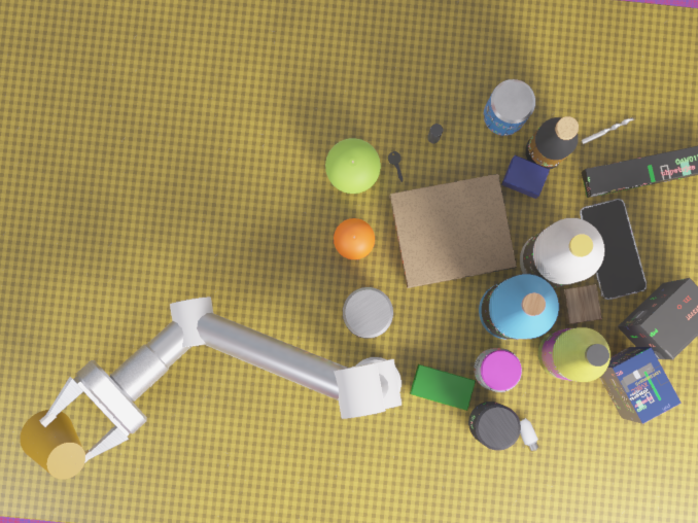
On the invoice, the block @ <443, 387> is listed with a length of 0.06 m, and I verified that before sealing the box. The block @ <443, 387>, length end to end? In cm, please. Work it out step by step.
Physical size = 6.0 cm (your figure)
No estimate is needed, so the answer is 6.0 cm.
